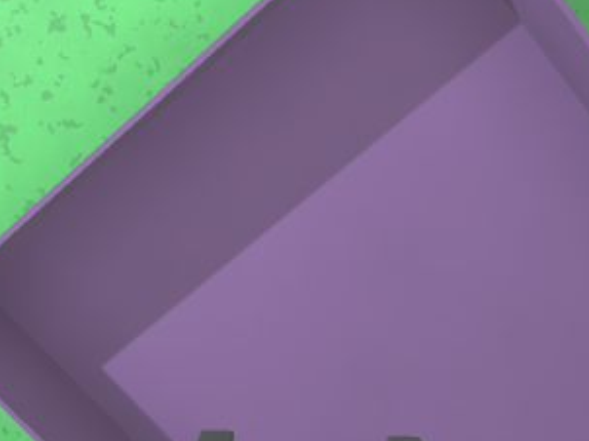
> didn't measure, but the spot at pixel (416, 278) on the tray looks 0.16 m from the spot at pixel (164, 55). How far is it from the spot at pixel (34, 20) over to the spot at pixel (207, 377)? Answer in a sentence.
It comes to 0.164 m.
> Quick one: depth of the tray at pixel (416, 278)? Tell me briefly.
0.291 m, roughly.
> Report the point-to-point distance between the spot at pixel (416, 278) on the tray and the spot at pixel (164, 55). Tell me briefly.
0.137 m or so.
